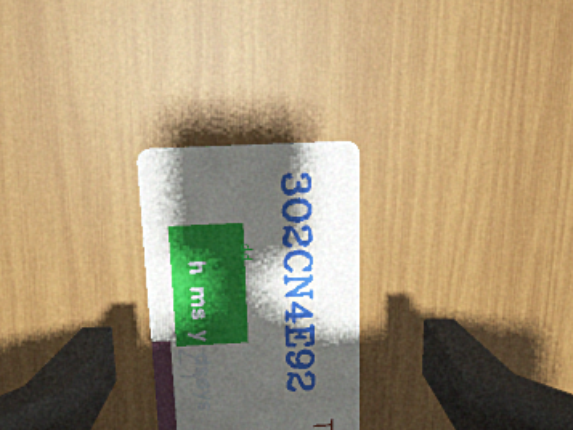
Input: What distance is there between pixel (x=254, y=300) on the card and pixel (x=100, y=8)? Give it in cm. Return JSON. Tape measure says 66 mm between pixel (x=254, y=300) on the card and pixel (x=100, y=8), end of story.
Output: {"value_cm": 6.6}
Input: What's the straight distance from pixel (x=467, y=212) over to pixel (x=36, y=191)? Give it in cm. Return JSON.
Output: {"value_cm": 9}
